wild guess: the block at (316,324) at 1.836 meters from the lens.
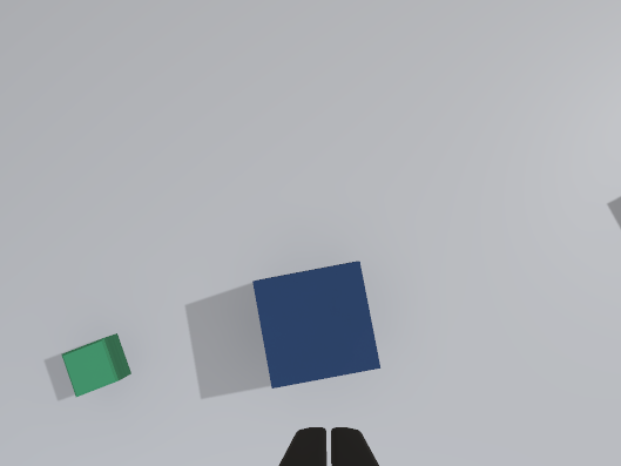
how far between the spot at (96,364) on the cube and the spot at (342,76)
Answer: 0.191 meters.
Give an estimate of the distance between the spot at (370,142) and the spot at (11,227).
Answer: 0.195 meters.
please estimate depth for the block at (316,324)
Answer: 0.267 meters.
